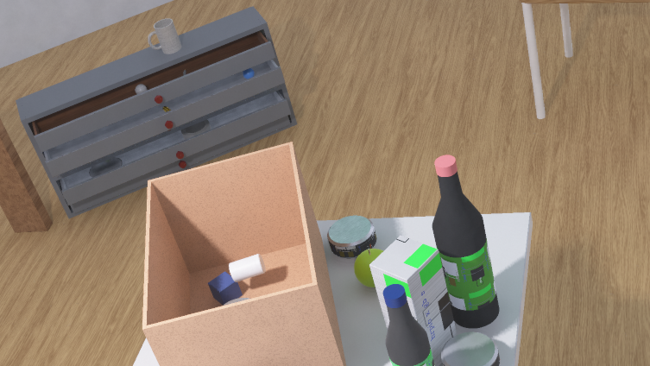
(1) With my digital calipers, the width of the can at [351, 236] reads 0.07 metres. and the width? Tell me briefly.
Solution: The span of the can at [351, 236] from edge to edge is 0.07 metres.
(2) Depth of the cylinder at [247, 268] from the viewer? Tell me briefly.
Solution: The camera is separated from the cylinder at [247, 268] by 1.5 metres.
